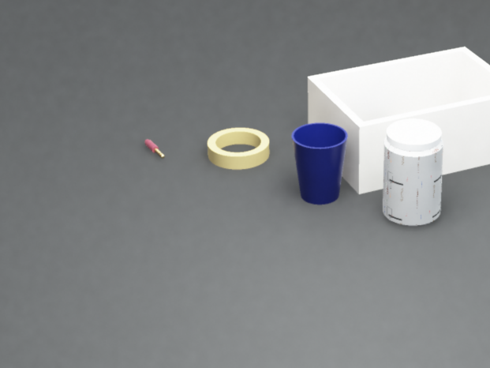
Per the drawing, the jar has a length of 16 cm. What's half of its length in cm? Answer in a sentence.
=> That would be 8 cm.
